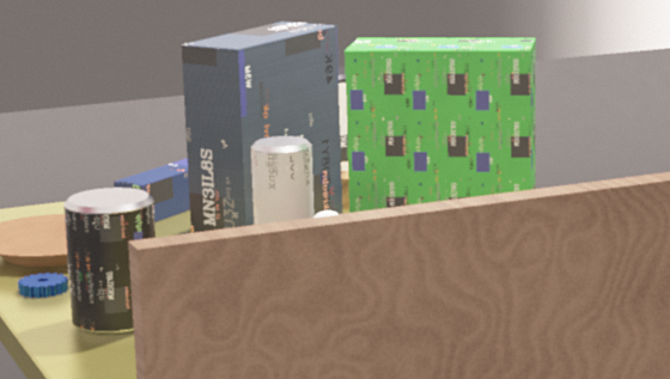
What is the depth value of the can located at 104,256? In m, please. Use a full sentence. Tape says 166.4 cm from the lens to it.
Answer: The can located at 104,256 is at a depth of 1.664 meters.
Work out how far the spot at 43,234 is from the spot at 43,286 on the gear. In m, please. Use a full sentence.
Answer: A string stretched from the spot at 43,286 on the gear to the spot at 43,234 would measure 0.225 meters.
